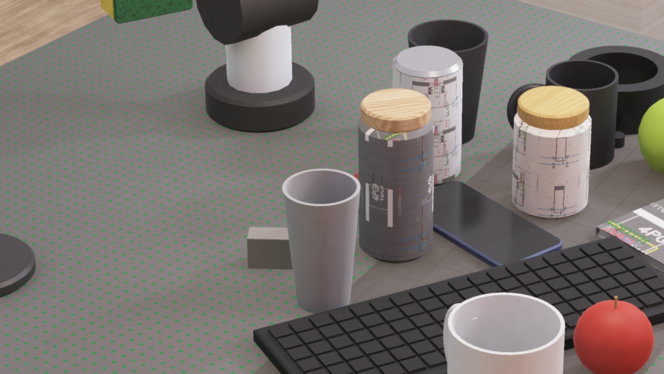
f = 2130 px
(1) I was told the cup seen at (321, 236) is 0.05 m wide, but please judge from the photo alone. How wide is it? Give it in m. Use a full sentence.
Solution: The cup seen at (321, 236) measures 0.06 m across.
